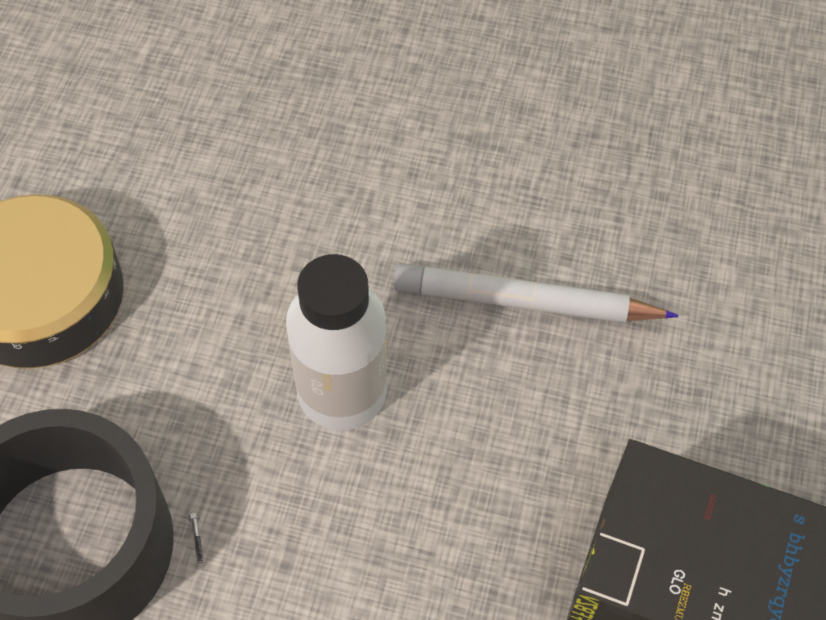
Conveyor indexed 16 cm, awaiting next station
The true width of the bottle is 4 cm.
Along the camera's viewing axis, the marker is 63 cm out.
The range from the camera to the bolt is 57 cm.
